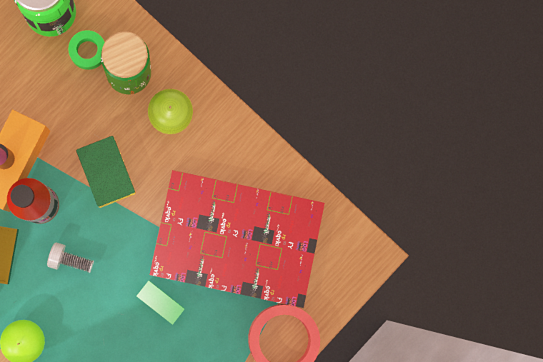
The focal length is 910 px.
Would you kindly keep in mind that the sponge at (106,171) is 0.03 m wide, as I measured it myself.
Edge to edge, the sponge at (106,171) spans 0.03 m.
